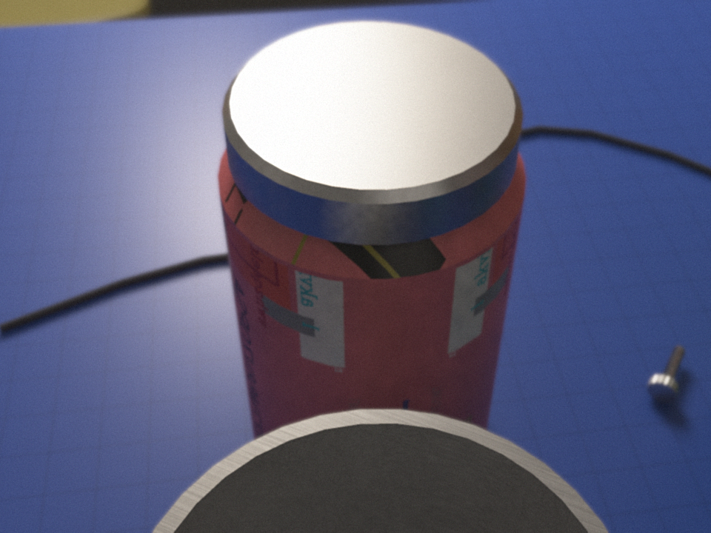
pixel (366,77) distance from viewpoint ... 0.209 m
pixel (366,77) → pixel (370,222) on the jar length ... 0.04 m
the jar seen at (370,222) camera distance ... 0.186 m
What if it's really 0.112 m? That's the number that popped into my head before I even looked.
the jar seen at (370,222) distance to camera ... 0.186 m
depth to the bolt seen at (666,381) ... 0.293 m
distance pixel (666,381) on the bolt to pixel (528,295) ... 0.06 m
